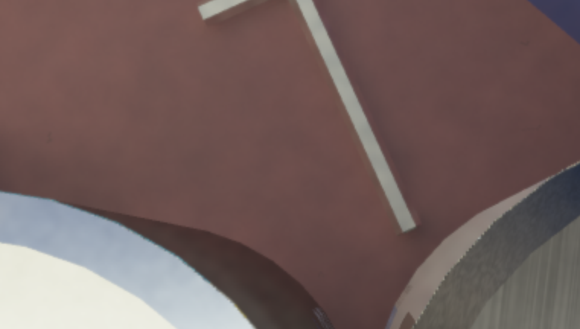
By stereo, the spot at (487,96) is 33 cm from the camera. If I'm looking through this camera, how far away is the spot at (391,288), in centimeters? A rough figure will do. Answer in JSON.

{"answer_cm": 33}

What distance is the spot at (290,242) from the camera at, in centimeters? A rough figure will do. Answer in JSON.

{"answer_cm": 33}

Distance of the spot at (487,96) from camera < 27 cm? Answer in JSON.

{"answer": false}

